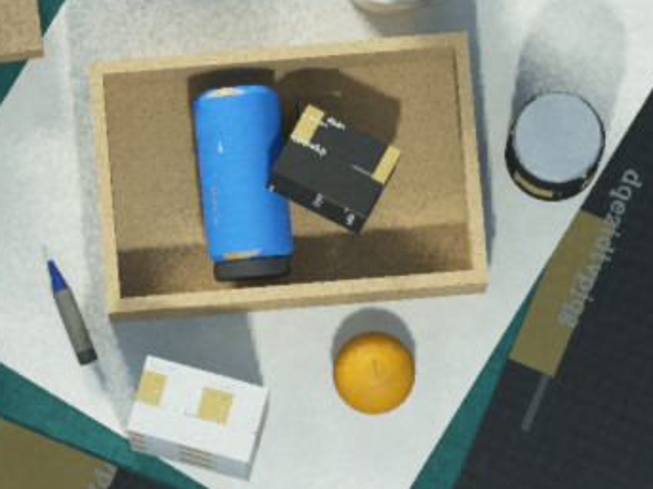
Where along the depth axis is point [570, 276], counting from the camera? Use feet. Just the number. 19.5
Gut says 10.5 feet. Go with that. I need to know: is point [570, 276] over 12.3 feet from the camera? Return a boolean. True
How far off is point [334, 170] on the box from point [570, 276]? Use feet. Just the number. 3
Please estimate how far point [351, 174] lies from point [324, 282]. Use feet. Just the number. 0.3
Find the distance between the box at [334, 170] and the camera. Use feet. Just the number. 16.6
